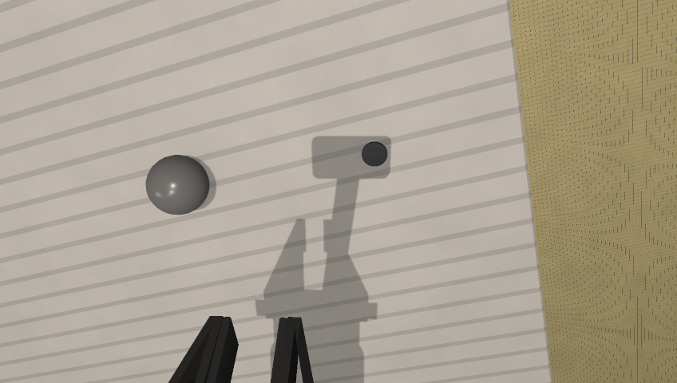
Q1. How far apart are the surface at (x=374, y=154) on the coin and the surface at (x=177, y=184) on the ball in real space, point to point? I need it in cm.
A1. 13.7

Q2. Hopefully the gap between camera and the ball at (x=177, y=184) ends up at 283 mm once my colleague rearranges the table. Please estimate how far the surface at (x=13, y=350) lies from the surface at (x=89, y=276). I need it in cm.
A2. 14

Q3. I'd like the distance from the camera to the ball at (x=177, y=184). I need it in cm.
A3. 29.4

